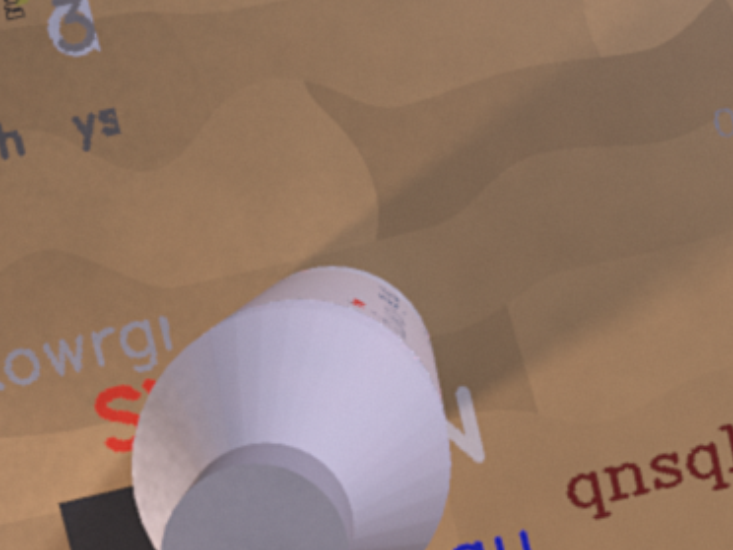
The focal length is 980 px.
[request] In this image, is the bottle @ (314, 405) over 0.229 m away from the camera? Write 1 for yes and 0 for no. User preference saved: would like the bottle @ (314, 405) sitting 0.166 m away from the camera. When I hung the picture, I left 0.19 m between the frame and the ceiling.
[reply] 0.
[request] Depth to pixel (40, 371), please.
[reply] 0.331 m.
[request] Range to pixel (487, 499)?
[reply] 0.329 m.
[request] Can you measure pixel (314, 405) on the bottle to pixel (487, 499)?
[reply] 0.161 m.
